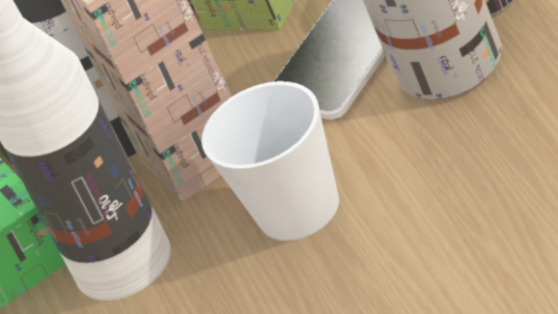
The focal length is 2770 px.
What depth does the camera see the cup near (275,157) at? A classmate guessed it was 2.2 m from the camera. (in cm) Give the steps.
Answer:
True size ≈ 7.9 cm
Edge pixels: (222, 174), (327, 150)
Size in pixels = sqrt((327 - 222)^2 + (174 - 150)^2) = 108 px
Distance = focal length * true size / size in pixels = 2770 * 7.9 / 108 = 202.6 cm
